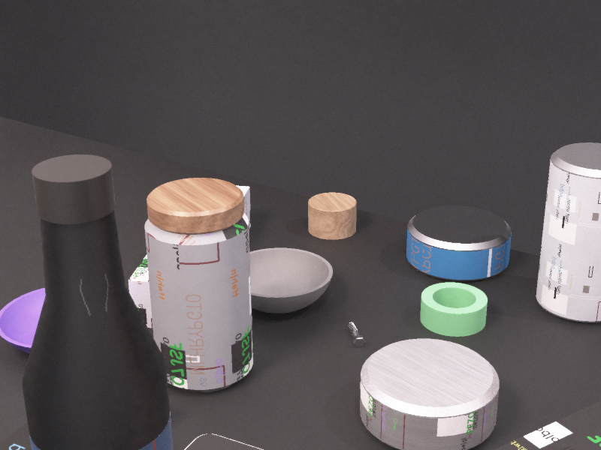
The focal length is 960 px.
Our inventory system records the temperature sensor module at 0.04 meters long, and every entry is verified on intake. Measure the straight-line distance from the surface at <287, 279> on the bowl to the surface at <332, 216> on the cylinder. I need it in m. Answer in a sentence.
It's about 0.095 metres.
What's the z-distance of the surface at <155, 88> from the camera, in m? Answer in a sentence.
I'd estimate 1.431 metres.
